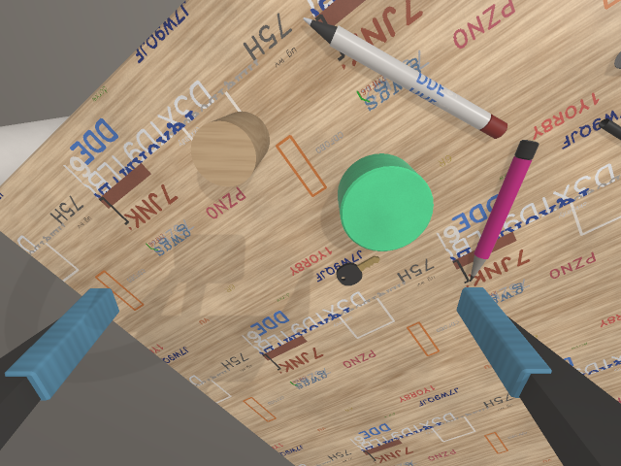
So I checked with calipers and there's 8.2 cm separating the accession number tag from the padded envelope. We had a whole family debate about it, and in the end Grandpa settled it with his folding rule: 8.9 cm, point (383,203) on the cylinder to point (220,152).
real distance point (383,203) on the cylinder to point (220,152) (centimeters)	8.9
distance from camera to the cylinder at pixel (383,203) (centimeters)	16.8
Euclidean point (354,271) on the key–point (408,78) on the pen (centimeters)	12.8
